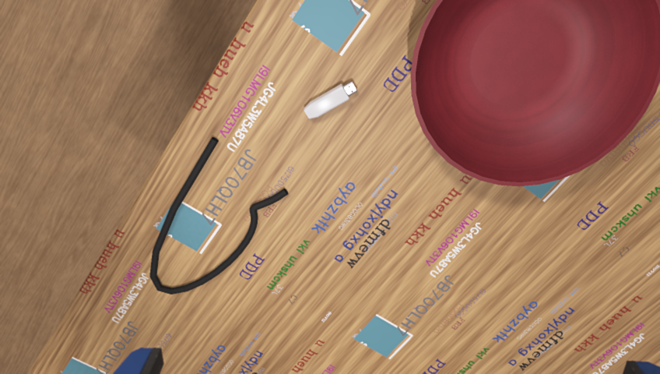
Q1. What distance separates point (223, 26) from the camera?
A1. Measured from the camera, point (223, 26) is 113.7 centimetres away.

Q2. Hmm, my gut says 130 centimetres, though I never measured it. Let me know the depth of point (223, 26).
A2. Seen from the camera, point (223, 26) lies at a depth of 113.7 centimetres.

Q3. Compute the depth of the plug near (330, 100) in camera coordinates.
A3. The z-distance from the camera to the plug near (330, 100) is 35.7 centimetres.

